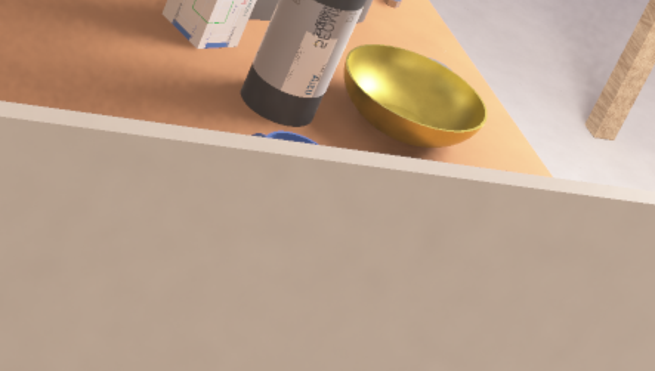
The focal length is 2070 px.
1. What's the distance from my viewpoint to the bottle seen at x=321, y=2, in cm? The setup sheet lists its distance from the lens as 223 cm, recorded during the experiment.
From what you told me, 223 cm.
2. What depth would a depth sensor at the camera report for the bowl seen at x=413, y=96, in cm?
246 cm.
